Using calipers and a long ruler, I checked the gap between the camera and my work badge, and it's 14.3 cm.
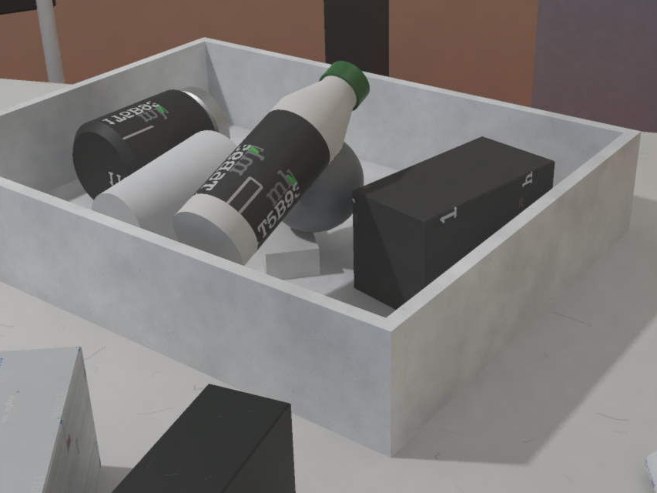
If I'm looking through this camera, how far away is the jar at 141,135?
73.6 cm.
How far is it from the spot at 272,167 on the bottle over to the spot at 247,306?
8.9 cm.
